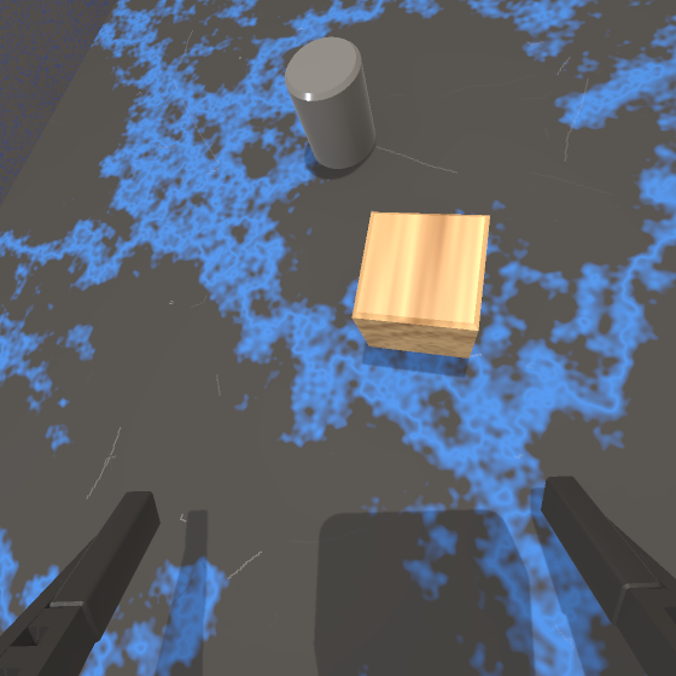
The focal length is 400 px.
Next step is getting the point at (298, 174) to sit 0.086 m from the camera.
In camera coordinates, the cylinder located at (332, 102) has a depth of 0.135 m.
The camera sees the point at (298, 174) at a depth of 0.172 m.
